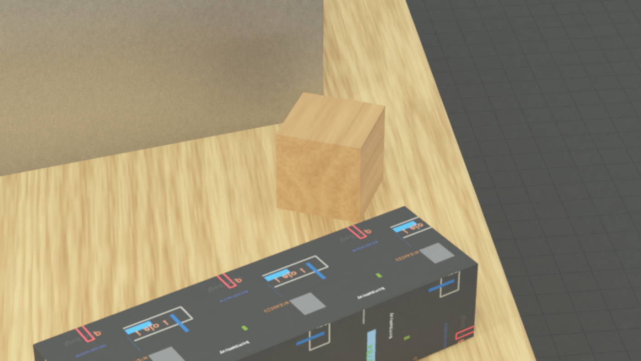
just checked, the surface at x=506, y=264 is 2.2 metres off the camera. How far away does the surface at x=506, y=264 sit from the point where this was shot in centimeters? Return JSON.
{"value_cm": 220}
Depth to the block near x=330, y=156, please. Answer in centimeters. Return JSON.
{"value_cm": 80.3}
